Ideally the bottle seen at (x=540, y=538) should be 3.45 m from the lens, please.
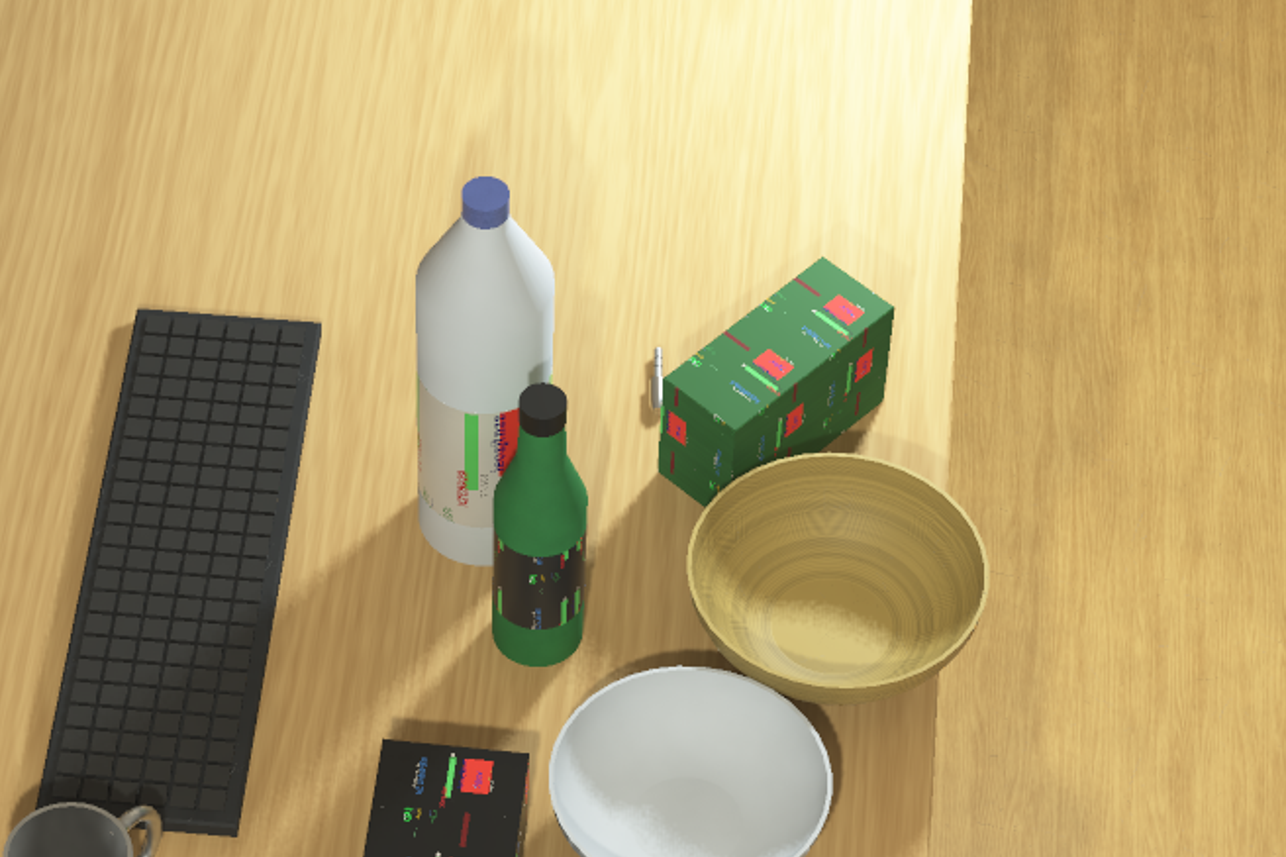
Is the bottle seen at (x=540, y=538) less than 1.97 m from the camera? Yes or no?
no
